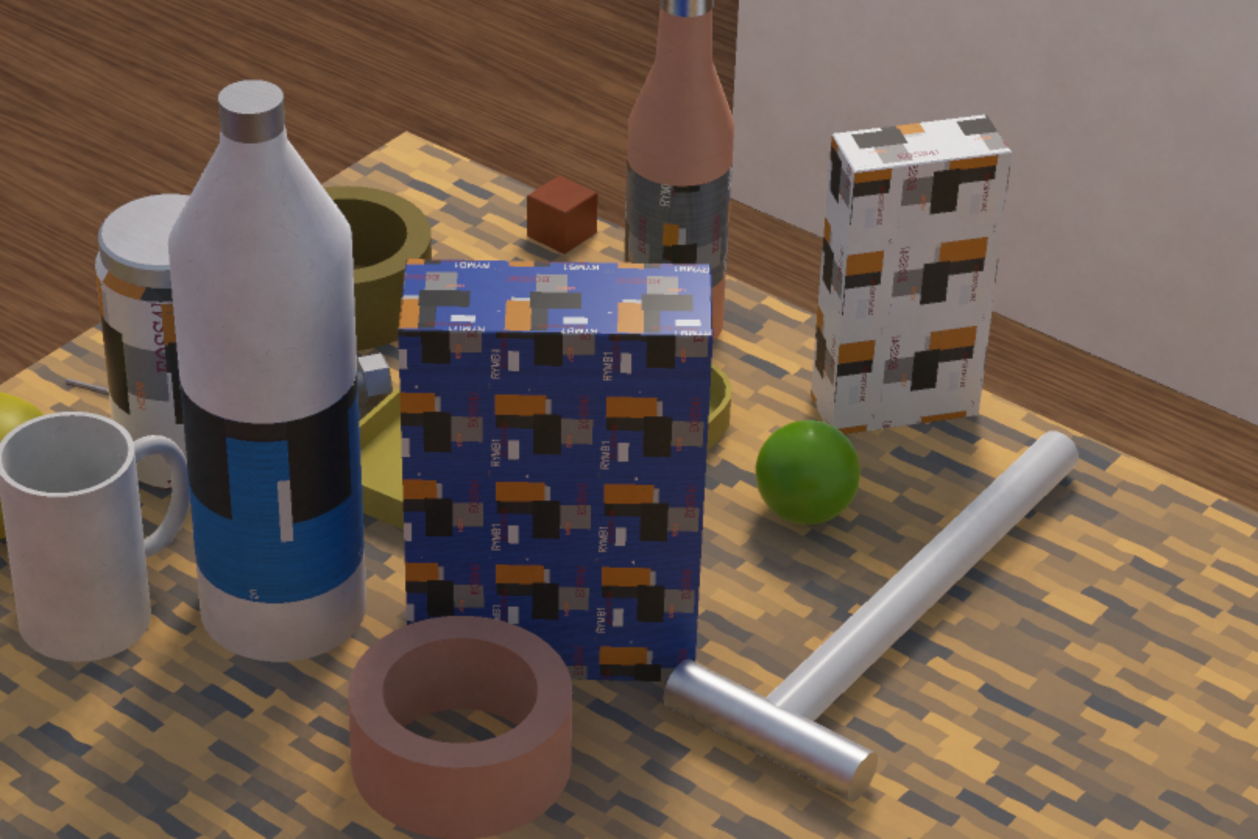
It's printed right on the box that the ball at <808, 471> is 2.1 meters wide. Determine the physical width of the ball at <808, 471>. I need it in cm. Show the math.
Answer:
2.1 meters can't be right, so I'll go by the picture.
Depth ≈ 158.6 cm
Endpoints: (770, 509), (844, 435)
Size in the image = √((844 - 770)² + (509 - 435)²) = 105 px
Focal length ≈ 2960 px
Real size = depth · size in the image / focal length = 158.6 · 105 / 2960 = 5.6 cm
